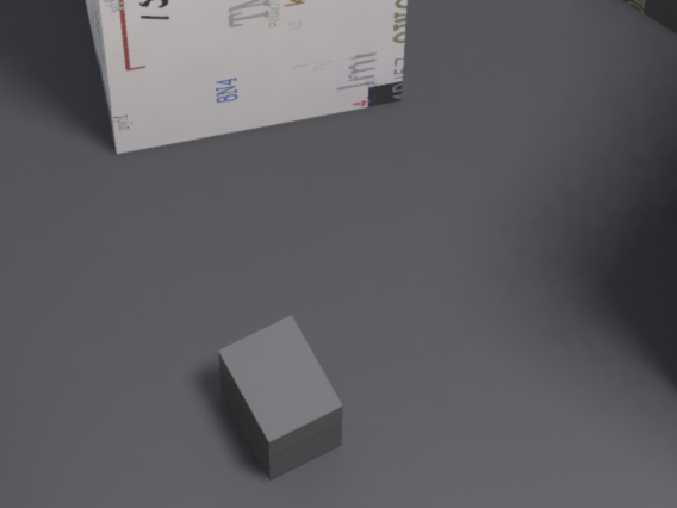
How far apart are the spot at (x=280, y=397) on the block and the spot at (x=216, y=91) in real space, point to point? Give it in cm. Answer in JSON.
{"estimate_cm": 7.8}
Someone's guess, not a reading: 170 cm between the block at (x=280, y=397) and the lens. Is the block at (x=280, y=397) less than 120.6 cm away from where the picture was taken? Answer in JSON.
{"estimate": true}
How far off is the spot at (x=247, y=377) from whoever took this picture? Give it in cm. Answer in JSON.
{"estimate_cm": 81.7}
